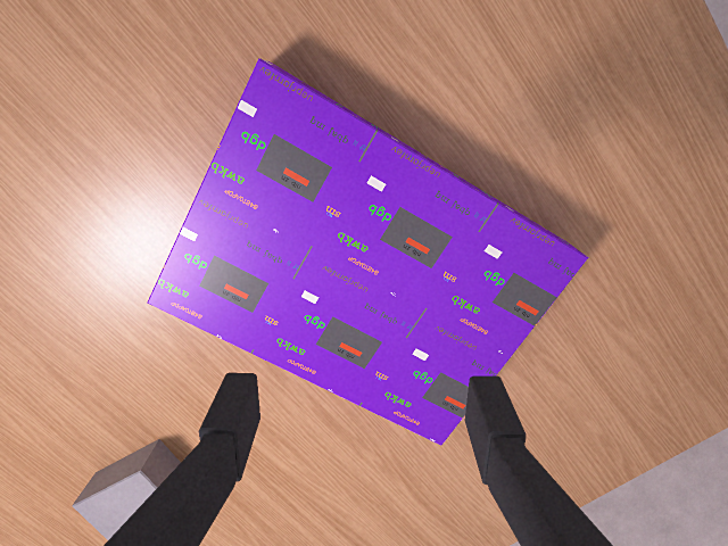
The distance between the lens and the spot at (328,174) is 0.258 metres.
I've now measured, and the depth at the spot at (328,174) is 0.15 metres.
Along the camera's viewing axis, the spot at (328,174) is 0.15 metres out.
